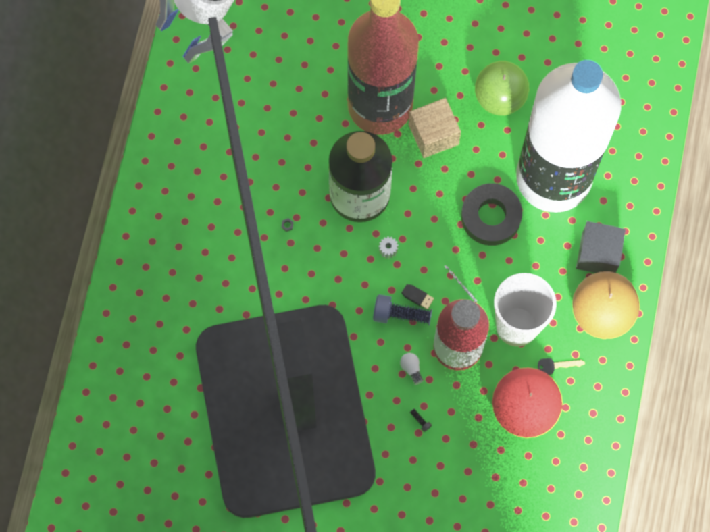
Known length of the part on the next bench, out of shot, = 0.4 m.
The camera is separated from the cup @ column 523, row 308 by 2.1 m.
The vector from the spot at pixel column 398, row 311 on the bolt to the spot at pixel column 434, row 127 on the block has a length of 0.2 m.
